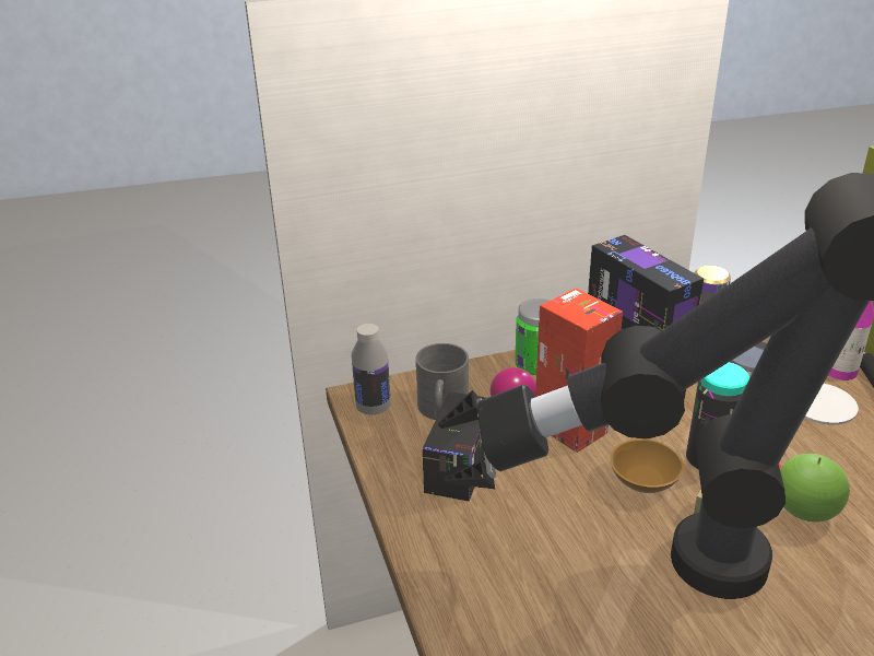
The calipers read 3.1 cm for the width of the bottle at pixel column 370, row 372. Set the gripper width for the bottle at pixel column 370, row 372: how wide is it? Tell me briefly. 3.1 cm, going by the figure you gave.
